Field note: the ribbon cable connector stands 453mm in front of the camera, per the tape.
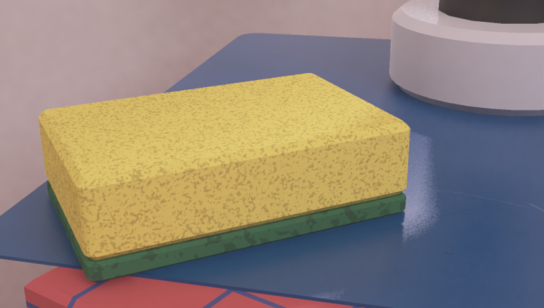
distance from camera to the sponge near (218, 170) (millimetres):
201
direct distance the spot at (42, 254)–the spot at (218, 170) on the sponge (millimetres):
56
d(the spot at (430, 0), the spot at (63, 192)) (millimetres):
226
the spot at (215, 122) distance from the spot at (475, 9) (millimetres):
152
